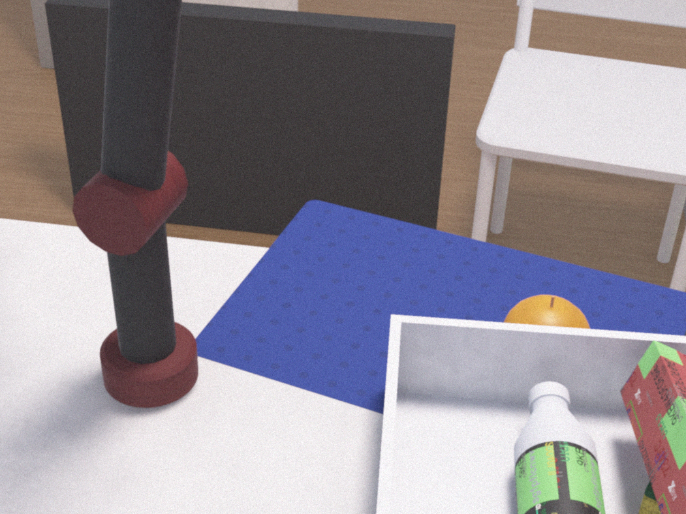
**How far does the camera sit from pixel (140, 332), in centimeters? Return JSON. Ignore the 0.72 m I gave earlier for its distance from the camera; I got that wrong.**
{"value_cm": 78.9}

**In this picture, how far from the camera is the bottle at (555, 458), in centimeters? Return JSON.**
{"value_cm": 70.7}

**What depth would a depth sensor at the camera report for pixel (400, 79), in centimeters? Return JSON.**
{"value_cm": 217.3}

